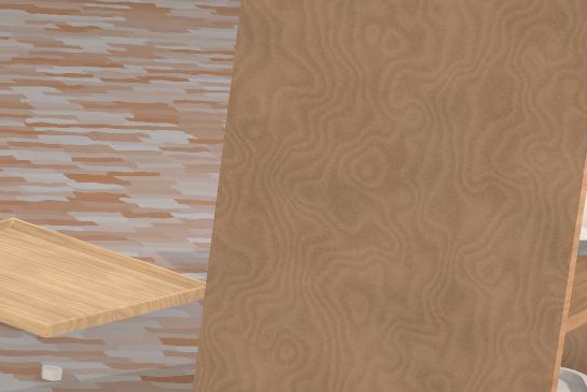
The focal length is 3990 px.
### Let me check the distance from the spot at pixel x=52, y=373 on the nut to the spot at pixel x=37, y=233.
1.4 feet

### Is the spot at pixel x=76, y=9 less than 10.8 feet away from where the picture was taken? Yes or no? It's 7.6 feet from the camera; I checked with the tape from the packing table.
Yes

